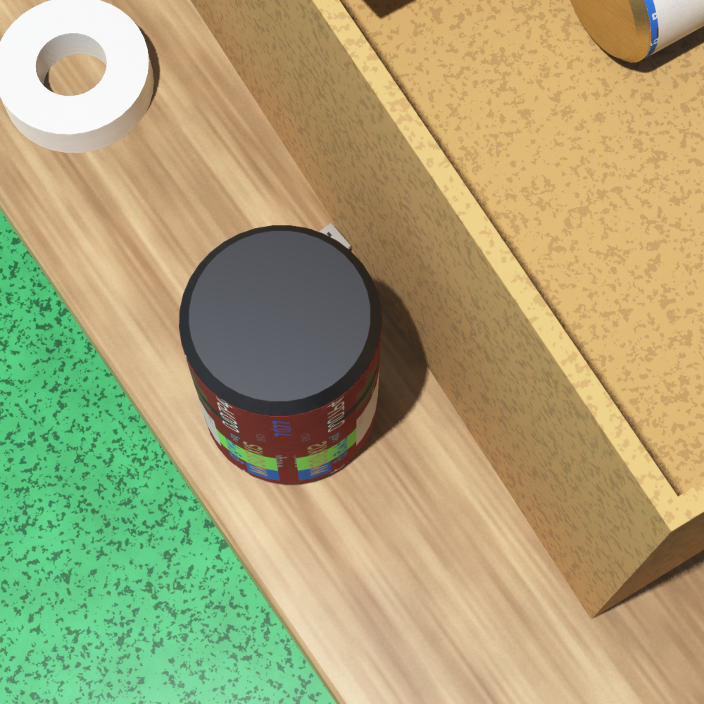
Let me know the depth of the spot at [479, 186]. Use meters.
0.7
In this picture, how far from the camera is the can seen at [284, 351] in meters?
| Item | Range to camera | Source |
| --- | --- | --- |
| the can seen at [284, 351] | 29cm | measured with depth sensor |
0.29
